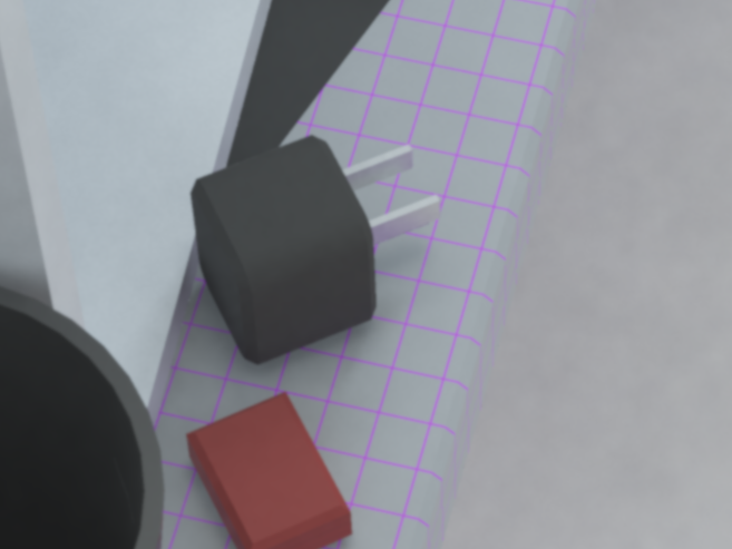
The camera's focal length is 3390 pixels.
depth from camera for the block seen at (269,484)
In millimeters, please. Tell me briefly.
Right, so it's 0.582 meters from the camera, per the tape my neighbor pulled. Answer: 582 millimeters.
